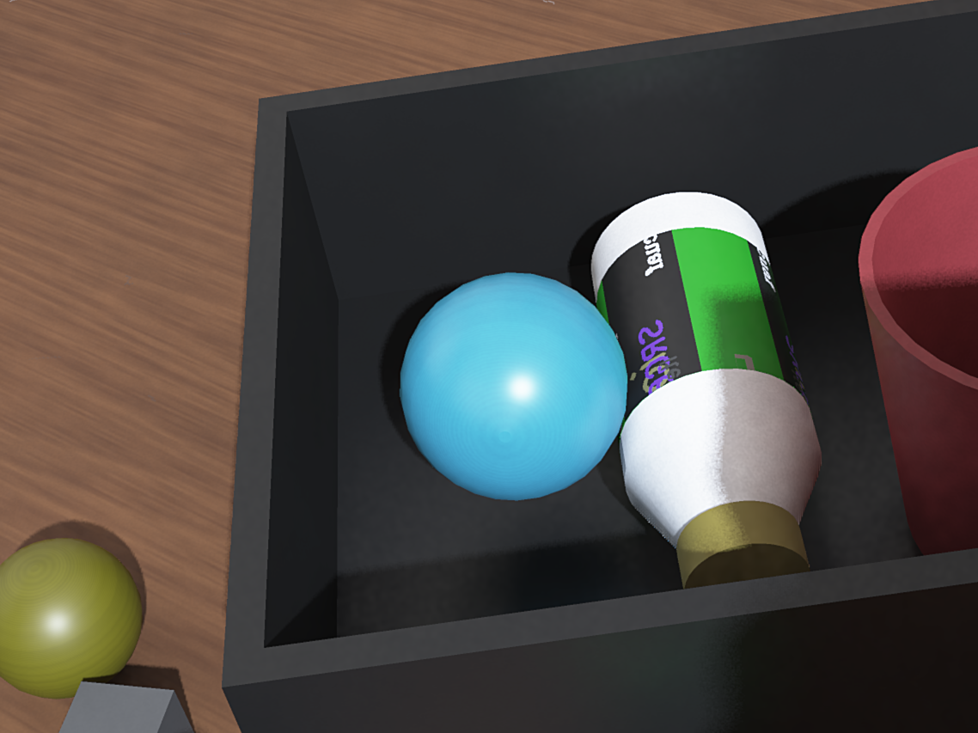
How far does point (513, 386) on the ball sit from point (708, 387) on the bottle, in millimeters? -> Around 49 millimetres
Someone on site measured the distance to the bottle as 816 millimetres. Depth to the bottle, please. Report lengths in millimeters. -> 816 millimetres
